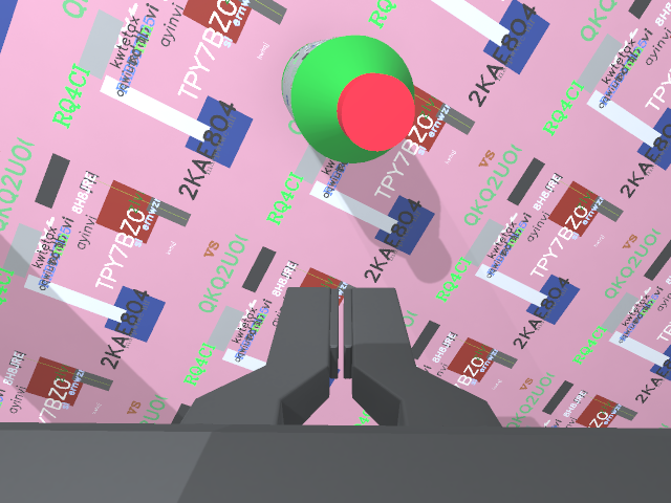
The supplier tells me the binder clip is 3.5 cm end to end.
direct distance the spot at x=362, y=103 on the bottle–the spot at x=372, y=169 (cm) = 19.1
